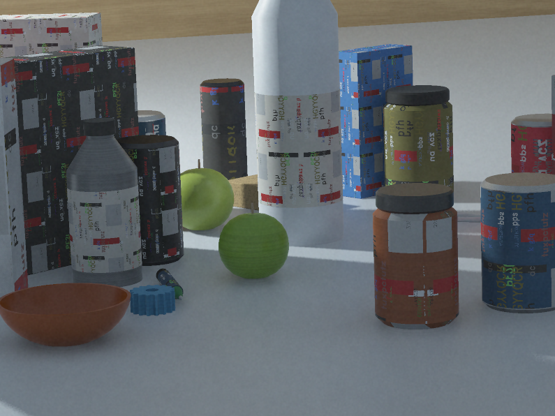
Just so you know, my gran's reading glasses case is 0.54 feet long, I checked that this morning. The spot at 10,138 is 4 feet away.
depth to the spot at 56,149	4 feet.
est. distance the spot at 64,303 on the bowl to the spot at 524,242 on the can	1 foot.
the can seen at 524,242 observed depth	4 feet.
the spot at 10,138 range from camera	4 feet.
